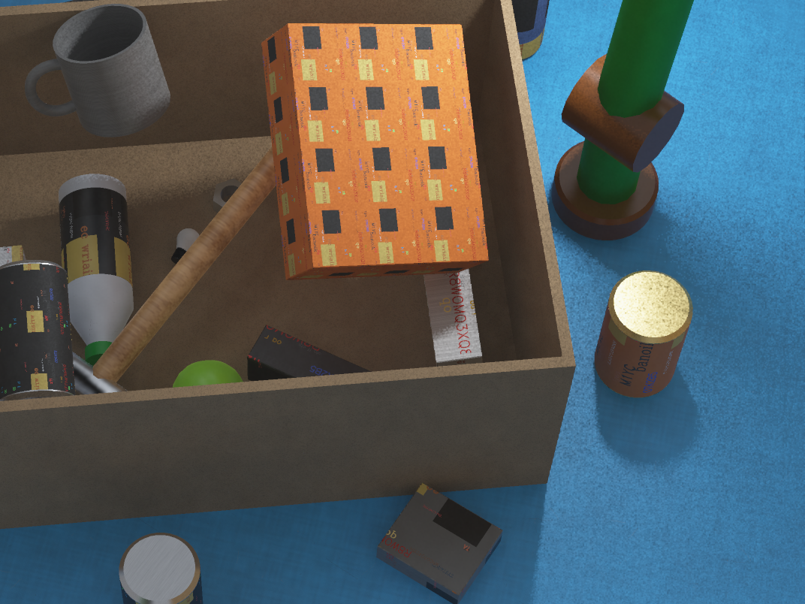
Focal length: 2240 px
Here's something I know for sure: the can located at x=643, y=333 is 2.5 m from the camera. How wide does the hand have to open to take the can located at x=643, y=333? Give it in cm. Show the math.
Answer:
Distance from the camera = 250.0 cm (given)
Opposite edges: (602, 323), (683, 344)
Size in the image = sqrt((683 - 602)^2 + (344 - 323)^2) = 84 px
True size = distance from the camera * size in the image / focal length = 250.0 * 84 / 2240 = 9.4 cm
